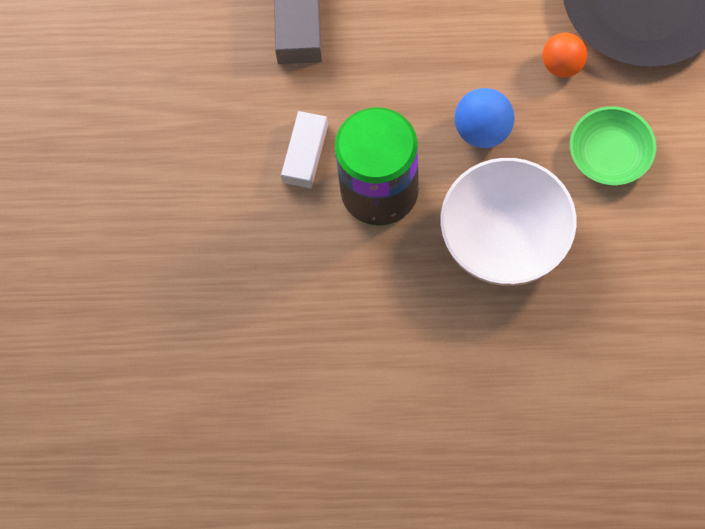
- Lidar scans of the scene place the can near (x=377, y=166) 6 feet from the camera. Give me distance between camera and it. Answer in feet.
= 6
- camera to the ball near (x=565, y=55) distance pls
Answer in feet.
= 6.4
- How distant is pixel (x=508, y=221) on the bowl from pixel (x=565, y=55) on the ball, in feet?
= 0.7
